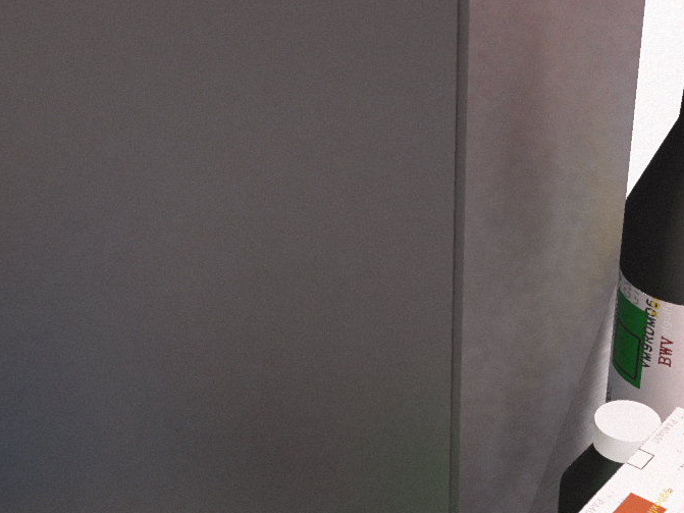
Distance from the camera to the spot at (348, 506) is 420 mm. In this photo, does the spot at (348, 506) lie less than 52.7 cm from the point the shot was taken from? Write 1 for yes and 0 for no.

1

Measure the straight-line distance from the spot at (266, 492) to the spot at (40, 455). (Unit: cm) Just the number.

9.5

